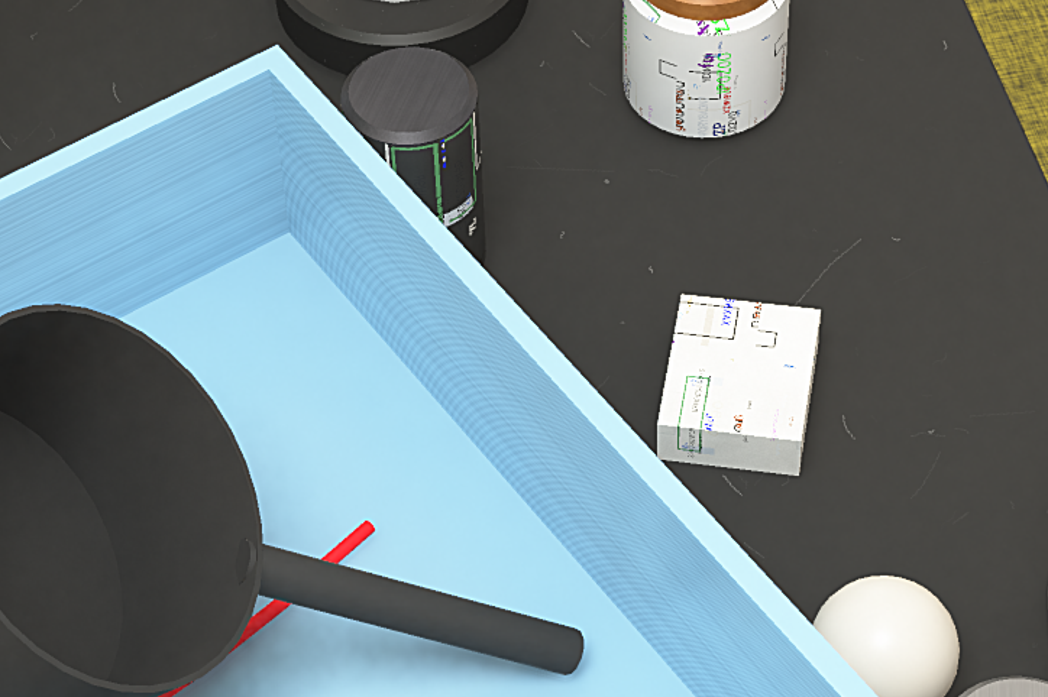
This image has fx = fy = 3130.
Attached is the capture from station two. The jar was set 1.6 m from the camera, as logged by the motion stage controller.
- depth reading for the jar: 1.6 m
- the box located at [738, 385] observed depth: 1.52 m
